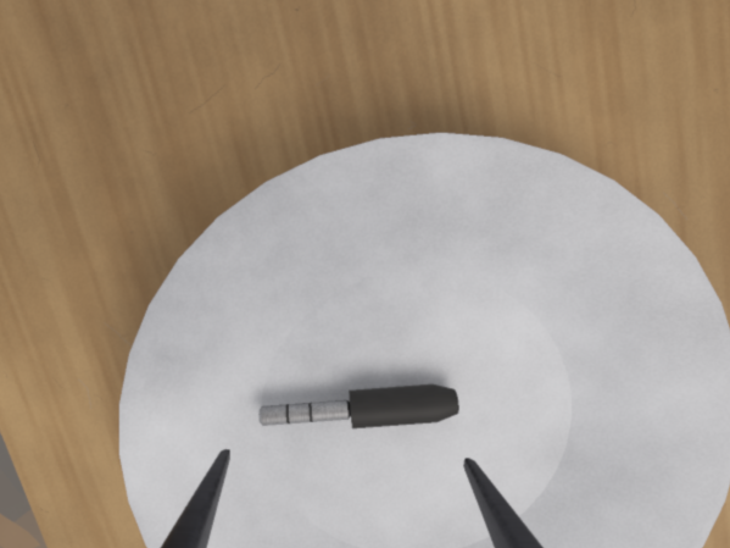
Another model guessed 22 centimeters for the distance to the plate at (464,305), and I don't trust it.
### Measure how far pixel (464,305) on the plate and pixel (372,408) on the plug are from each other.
Approximately 4.5 centimeters

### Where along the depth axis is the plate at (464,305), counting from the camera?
Approximately 17 centimeters

